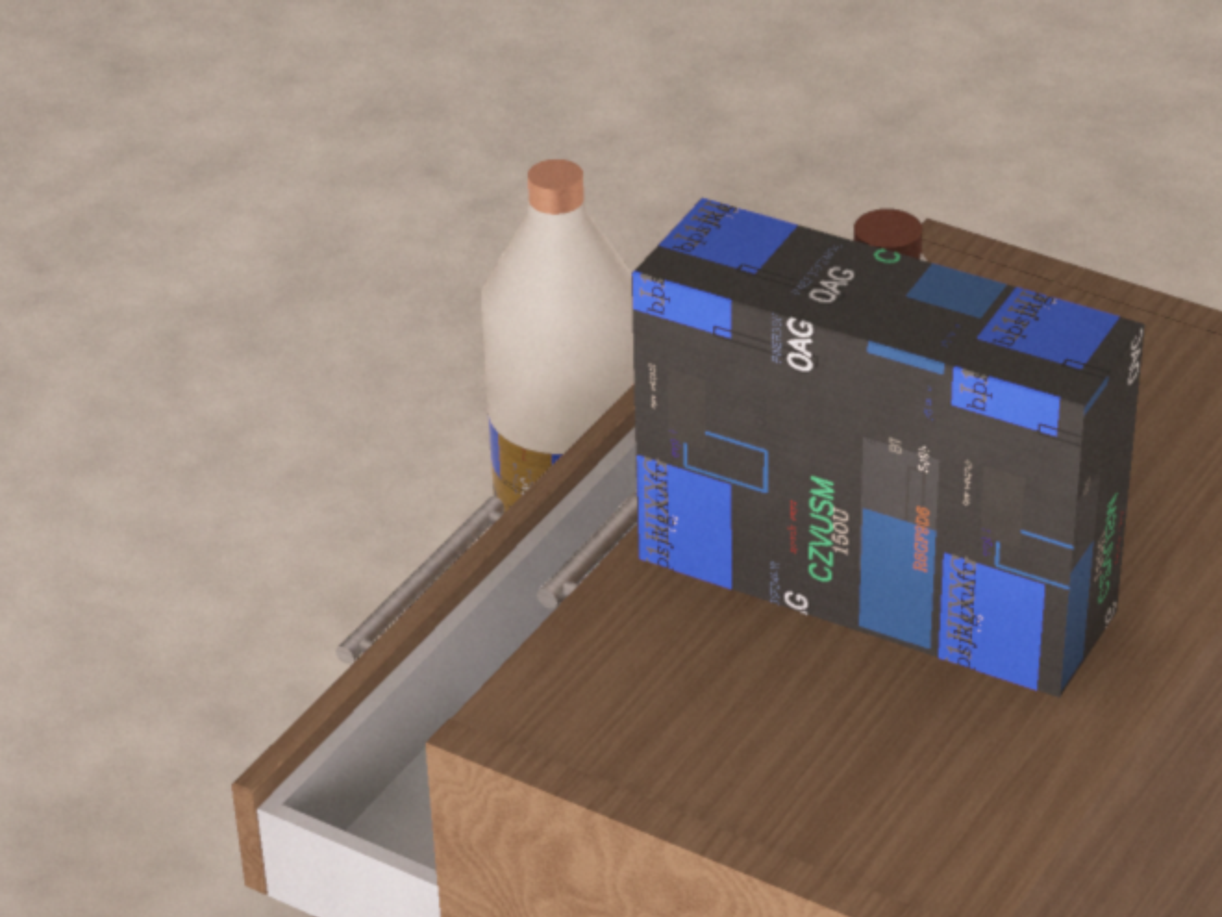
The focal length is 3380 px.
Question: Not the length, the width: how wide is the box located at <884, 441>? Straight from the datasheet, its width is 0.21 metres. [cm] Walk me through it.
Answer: Real size ≈ 21.0 cm (as stated)
No estimate is needed, so the answer is 21.0 cm.
